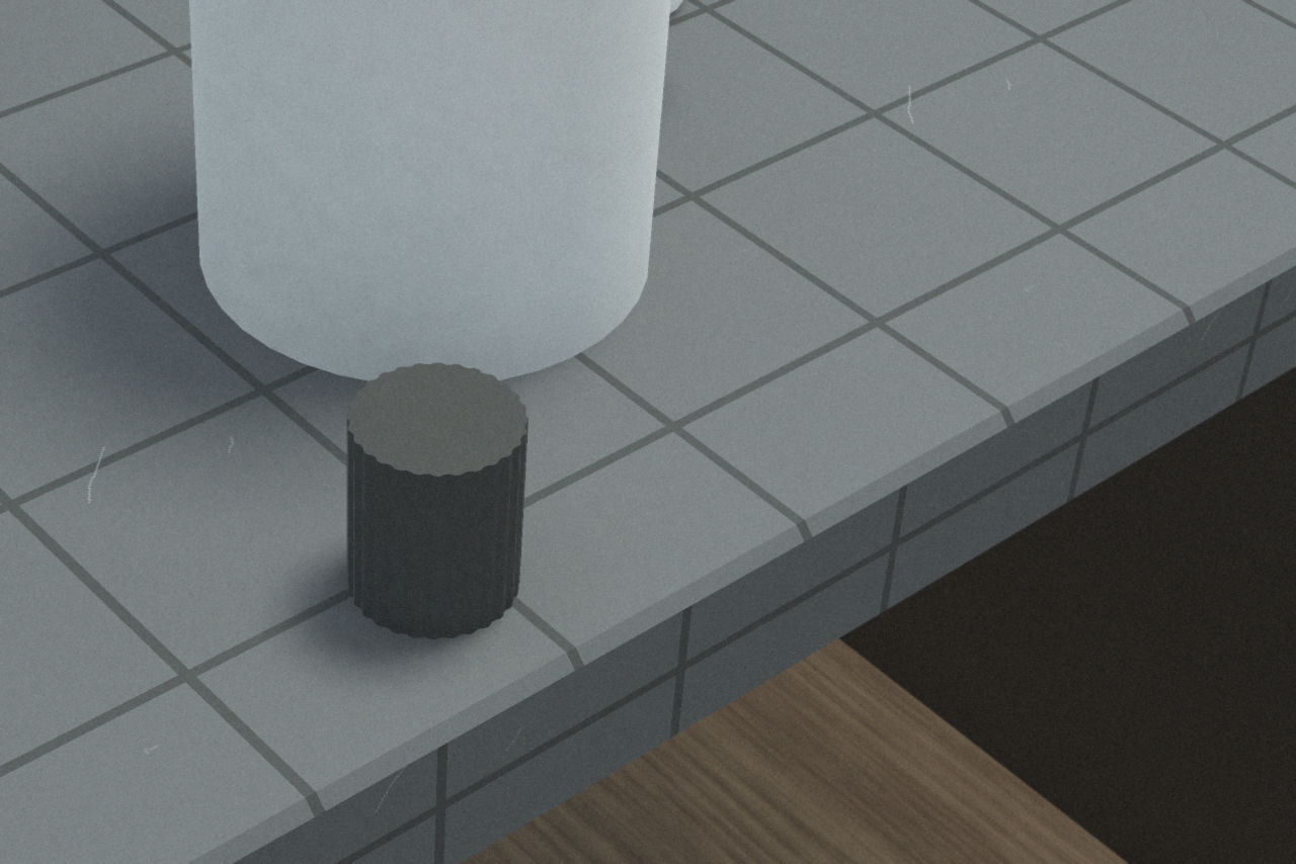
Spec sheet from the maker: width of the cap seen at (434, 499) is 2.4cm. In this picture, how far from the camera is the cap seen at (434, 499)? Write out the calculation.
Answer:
Actual size = 2.4 cm (your figure)
Edge pixels: (346, 500), (523, 500)
Size in the image = 523 − 346 = 177 px
Focal length ≈ 2780 px
Distance from the camera = focal length × actual size ÷ size in the image = 2780 × 2.4 ÷ 177 = 37.7 cm
